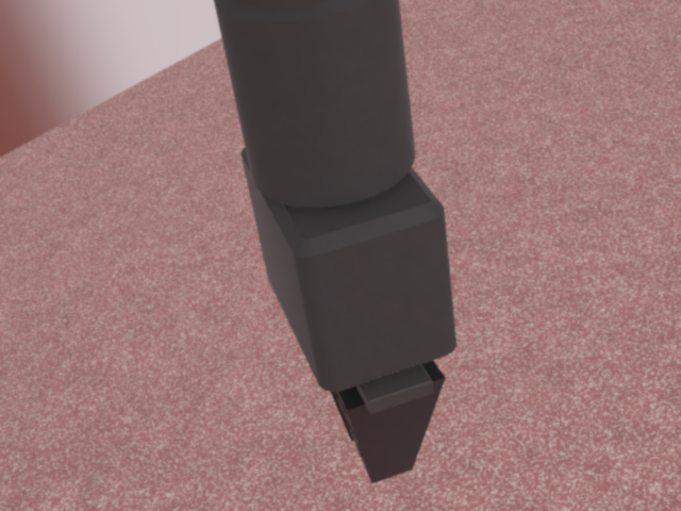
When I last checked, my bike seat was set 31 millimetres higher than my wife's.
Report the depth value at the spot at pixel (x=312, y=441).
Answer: Around 2062 millimetres
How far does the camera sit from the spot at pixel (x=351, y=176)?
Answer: Around 314 millimetres
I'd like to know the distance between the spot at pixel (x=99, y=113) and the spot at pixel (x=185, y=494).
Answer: Around 2438 millimetres
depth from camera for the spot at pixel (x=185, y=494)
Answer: Around 2030 millimetres
